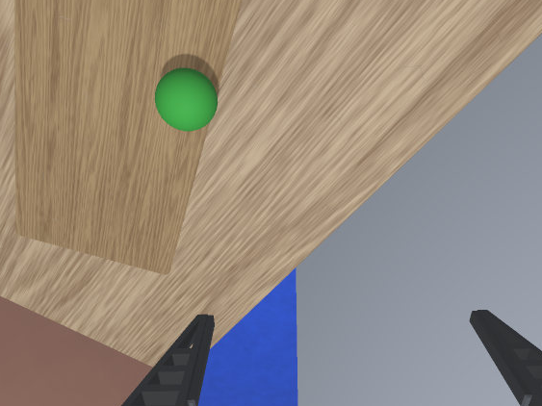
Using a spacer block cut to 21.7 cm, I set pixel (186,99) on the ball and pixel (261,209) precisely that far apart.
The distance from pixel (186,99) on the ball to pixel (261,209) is 21.7 cm.
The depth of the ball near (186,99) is 45.2 cm.
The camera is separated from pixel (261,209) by 60.7 cm.
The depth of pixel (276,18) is 47.3 cm.
